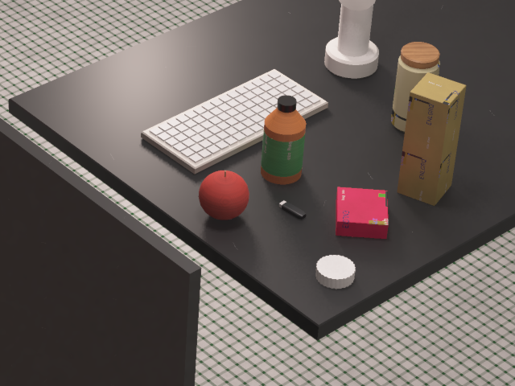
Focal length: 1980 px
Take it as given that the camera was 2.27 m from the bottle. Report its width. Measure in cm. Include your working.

Distance from the camera = 227.0 cm (as stated)
Edges: (263, 137), (303, 141)
Size in the image = sqrt((303 - 263)**2 + (141 - 137)**2) = 40 px
Real size = distance from the camera * size in the image / focal length = 227.0 * 40 / 1980 = 4.6 cm
